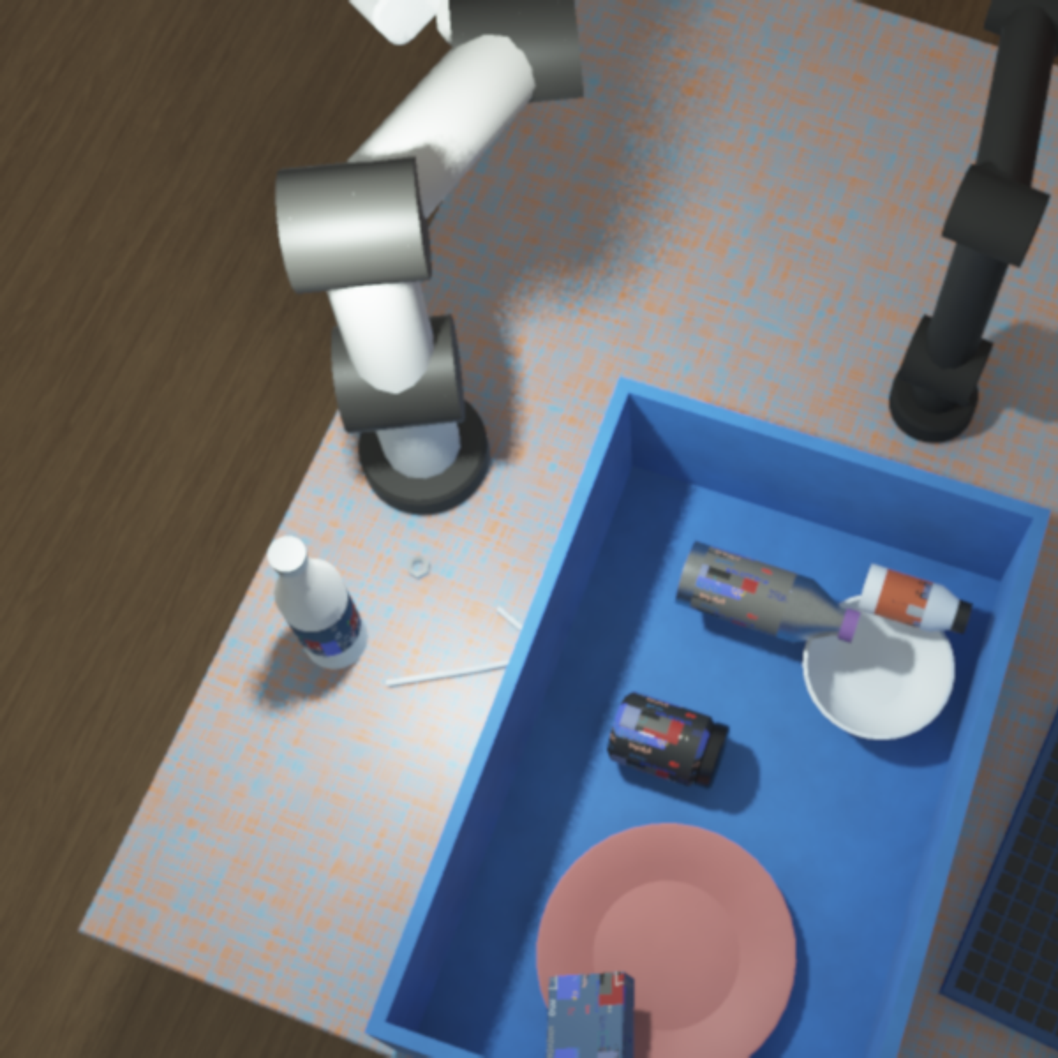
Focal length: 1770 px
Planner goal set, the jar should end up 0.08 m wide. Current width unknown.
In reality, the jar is 0.06 m wide.
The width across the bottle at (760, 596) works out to 0.06 m.
